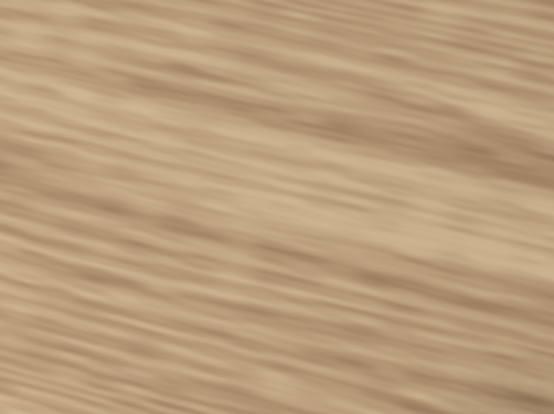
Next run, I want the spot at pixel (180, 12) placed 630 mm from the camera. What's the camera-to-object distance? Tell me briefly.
The distance between the lens and the spot at pixel (180, 12) is 179 mm.
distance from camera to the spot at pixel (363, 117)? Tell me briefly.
The spot at pixel (363, 117) sits 171 mm from the camera.
